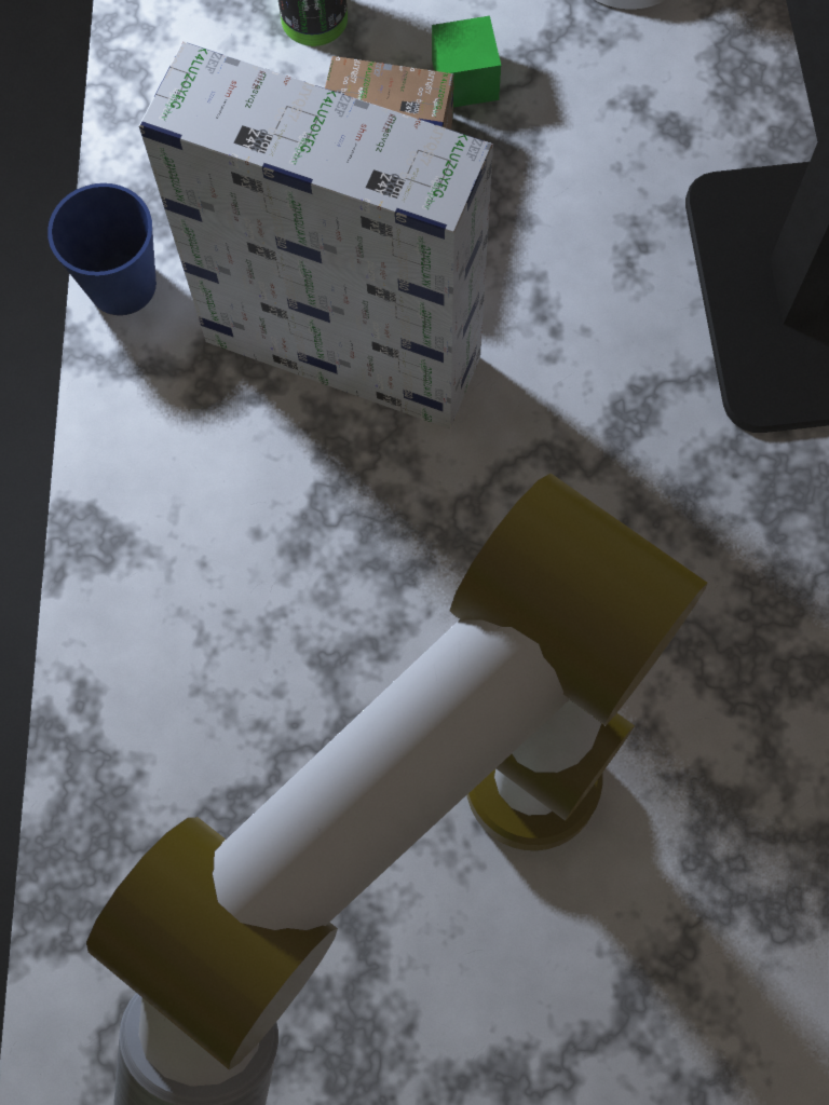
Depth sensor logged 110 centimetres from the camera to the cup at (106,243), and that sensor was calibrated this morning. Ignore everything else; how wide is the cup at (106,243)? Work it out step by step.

Depth = 110.0 cm (your figure)
Edge pixels: (53, 253), (153, 246)
Apparent size = √((153 - 53)² + (253 - 246)²) = 100 px
Focal length ≈ 1590 px
Physical size = depth × apparent size / focal length = 110.0 × 100 / 1590 = 6.9 cm
